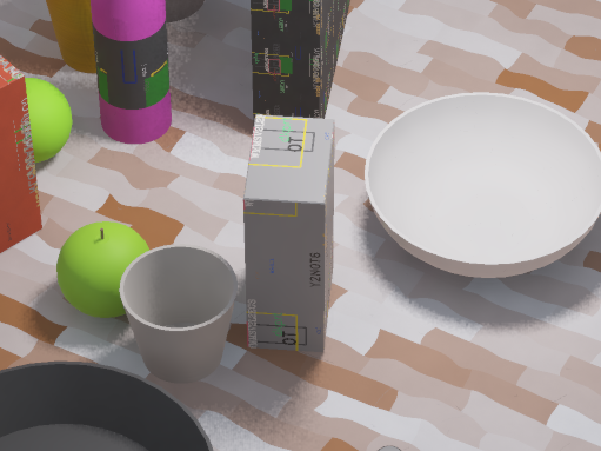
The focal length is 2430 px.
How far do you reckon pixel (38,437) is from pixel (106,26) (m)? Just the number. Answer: 0.35
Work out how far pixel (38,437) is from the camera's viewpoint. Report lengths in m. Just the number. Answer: 1.82
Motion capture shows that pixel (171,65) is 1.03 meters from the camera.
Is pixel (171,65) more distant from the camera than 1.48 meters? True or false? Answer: False
